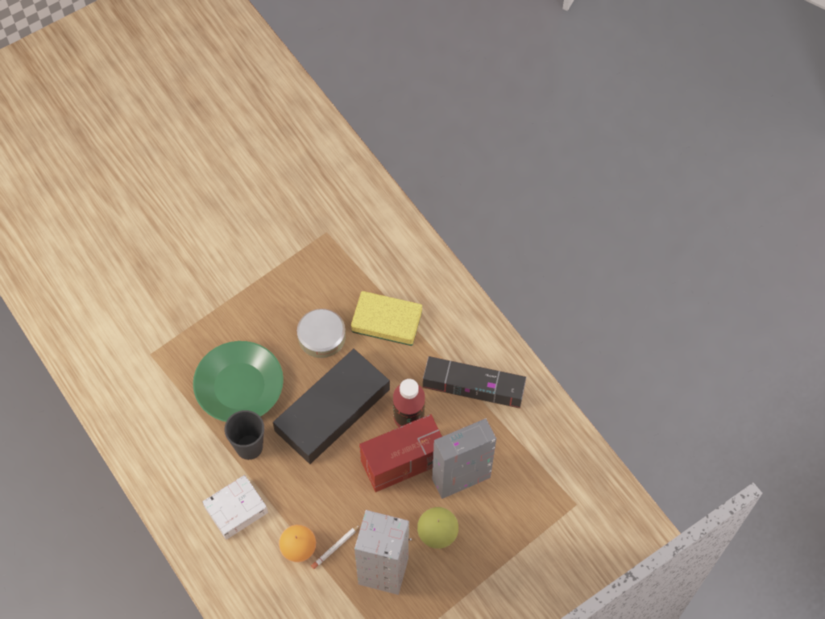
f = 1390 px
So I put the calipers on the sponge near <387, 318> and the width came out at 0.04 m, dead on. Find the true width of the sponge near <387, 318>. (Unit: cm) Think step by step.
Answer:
Real size: about 4.0 cm (from the question)
There's nothing to calculate: the width is 4.0 cm.
